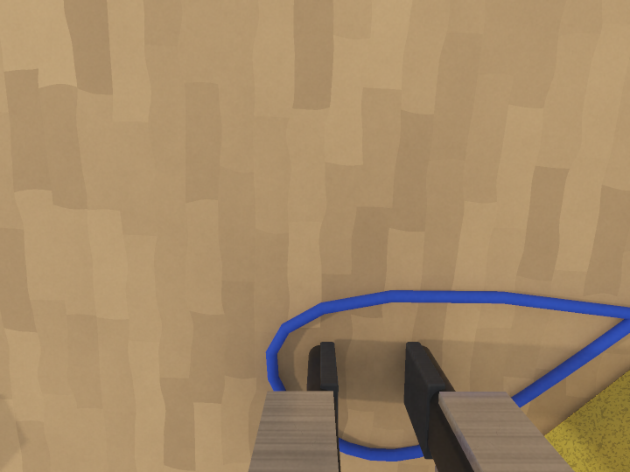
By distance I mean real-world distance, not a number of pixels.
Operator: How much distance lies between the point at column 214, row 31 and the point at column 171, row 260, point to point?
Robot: 0.081 meters.
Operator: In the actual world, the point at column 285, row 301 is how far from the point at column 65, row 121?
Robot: 0.1 meters.
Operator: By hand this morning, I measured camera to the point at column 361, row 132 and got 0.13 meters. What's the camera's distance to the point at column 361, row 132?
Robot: 0.13 meters.
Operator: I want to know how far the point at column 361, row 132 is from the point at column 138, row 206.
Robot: 0.085 meters.
